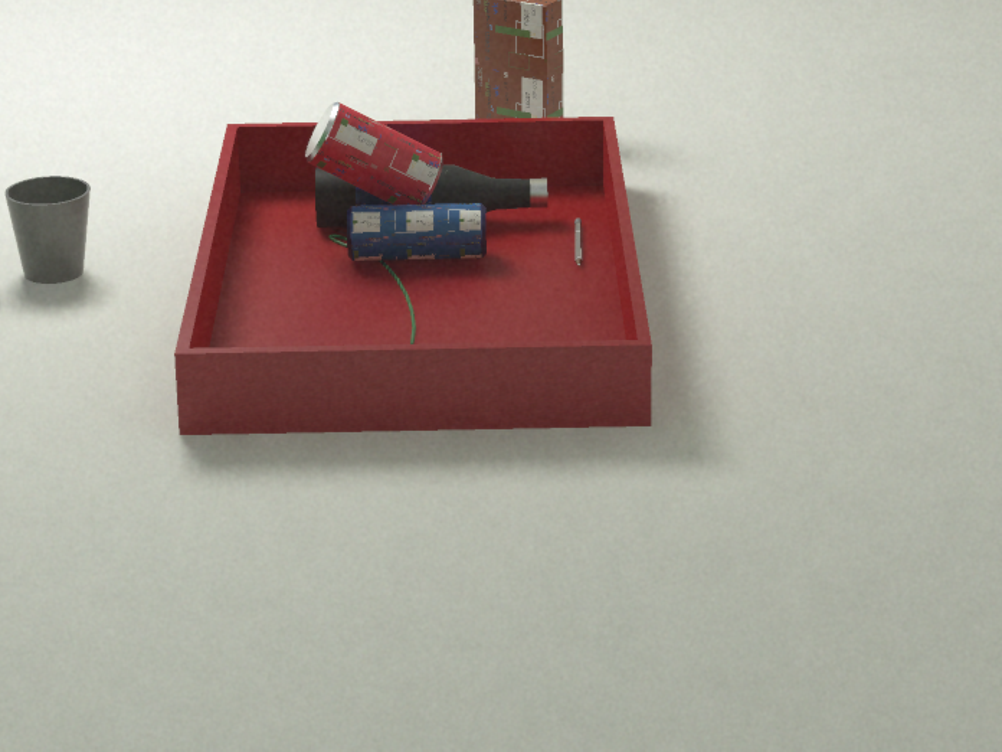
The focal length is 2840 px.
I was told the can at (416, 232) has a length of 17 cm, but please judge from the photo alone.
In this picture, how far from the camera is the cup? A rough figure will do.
Close to 270 cm.
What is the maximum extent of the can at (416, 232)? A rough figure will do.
Roughly 13 cm at its longest.
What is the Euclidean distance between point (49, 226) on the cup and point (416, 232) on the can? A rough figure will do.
My estimate is 35 cm.
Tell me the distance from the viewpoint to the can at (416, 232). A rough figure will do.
I'd say 273 cm.
